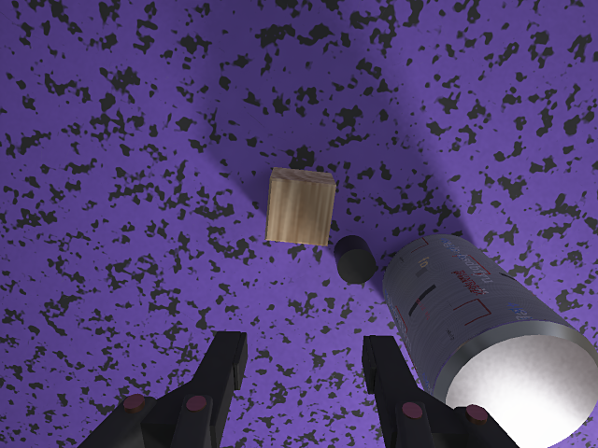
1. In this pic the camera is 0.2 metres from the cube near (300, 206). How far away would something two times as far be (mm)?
400 mm
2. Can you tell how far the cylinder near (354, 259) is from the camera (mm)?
224 mm
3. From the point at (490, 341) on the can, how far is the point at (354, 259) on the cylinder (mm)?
93 mm
